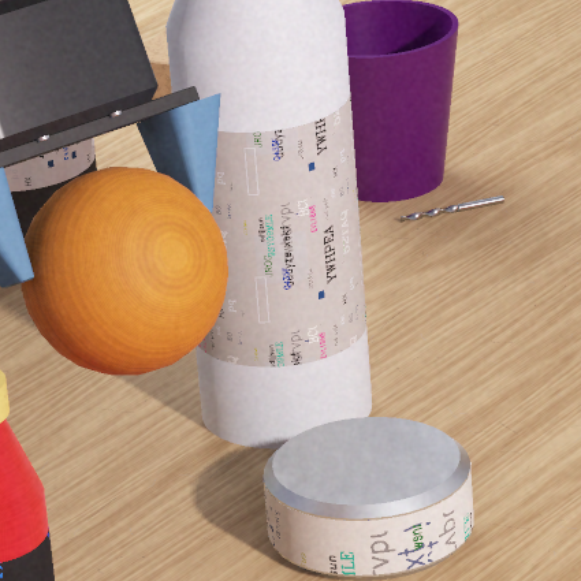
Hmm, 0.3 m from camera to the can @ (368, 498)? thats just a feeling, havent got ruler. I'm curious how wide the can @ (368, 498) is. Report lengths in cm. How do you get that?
Distance from the camera ≈ 144.8 cm
Endpoints: (266, 504), (472, 492)
Apparent size = √((472 − 266)² + (504 − 492)²) = 206 px
Focal length ≈ 3560 px
Physical size = distance from the camera × apparent size ÷ focal length = 144.8 × 206 ÷ 3560 = 8.4 cm
